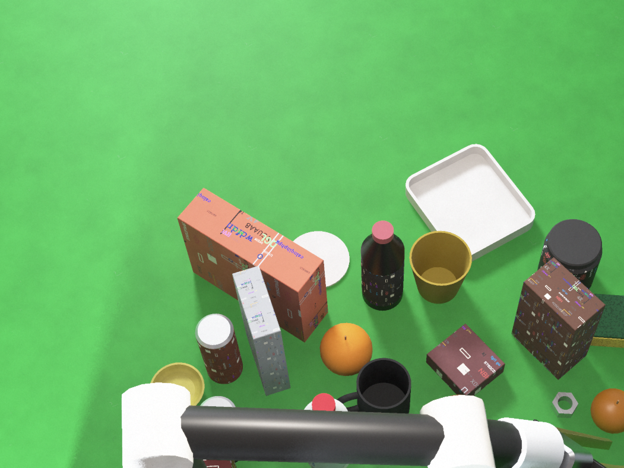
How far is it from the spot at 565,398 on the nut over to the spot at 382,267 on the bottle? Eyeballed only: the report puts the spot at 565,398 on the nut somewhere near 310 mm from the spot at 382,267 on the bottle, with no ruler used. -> 324 mm.
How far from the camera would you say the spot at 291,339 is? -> 1735 mm.
